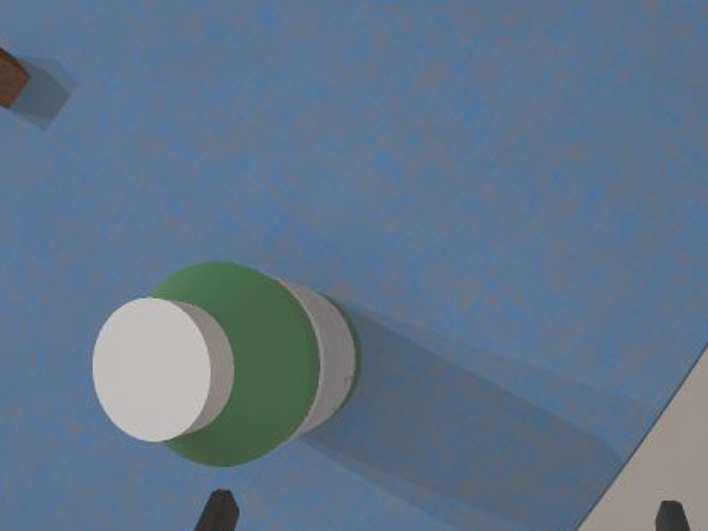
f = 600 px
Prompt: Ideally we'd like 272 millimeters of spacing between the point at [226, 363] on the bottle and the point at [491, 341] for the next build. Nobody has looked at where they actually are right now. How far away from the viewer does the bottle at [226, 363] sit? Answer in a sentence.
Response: Measured from the camera, the bottle at [226, 363] is 127 millimeters away.

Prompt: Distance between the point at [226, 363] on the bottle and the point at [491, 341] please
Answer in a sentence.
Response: Taking depth into account, the point at [226, 363] on the bottle and the point at [491, 341] are 120 millimeters apart.

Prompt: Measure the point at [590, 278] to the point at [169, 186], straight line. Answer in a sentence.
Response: A string stretched from the point at [590, 278] to the point at [169, 186] would measure 178 millimeters.

